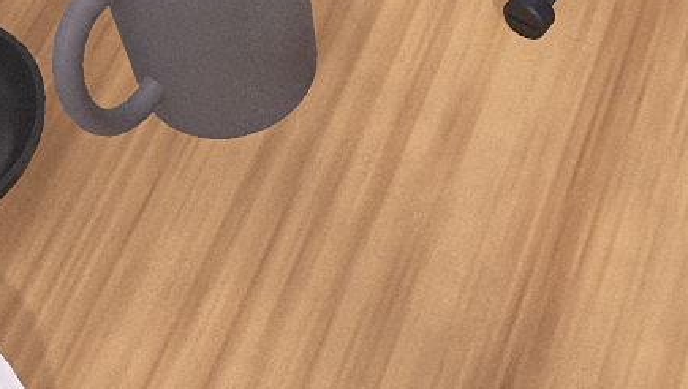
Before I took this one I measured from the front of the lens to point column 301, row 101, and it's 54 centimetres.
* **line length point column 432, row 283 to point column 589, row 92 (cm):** 12
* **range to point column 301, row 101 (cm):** 54
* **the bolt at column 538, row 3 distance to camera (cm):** 53
